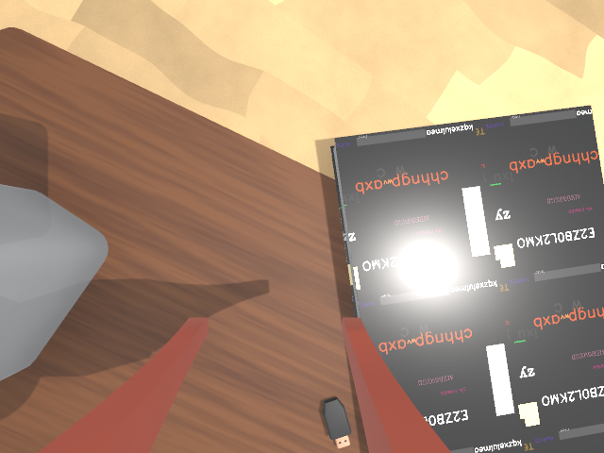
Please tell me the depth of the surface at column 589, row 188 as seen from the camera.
199 millimeters
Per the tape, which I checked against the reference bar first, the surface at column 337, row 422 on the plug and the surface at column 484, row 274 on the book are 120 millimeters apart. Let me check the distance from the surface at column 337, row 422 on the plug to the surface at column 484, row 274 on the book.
120 millimeters
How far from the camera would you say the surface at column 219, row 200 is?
201 millimeters
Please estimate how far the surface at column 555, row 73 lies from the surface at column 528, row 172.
78 millimeters
